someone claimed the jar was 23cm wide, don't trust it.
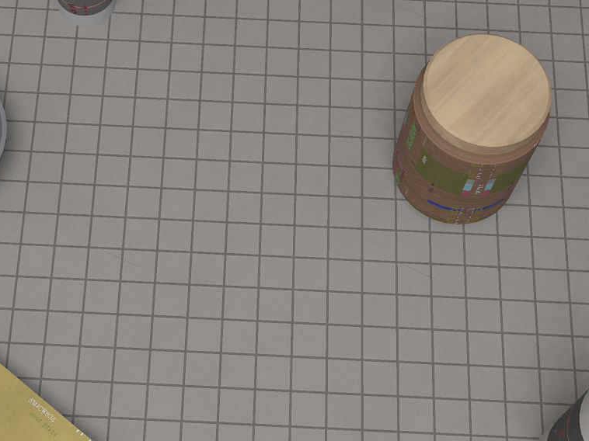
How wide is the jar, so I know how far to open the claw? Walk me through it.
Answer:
Distance ≈ 80.9 cm
Opposite edges: (410, 98), (530, 158)
Apparent span = √((530 − 410)² + (158 − 98)²) = 134 px
Focal length ≈ 1330 px
Real span = distance × apparent span / focal length = 80.9 × 134 / 1330 = 8.2 cm
